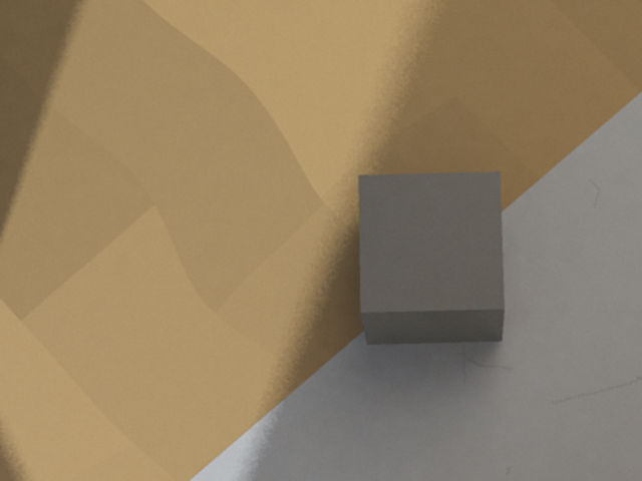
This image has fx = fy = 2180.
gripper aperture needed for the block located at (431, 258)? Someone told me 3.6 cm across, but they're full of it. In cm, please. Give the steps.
Depth ≈ 61.2 cm
Edges: (360, 259), (501, 256)
Apparent size = √((501 − 360)² + (259 − 256)²) = 141 px
Physical size = depth × apparent size ÷ focal length = 61.2 × 141 ÷ 2180 = 4.0 cm
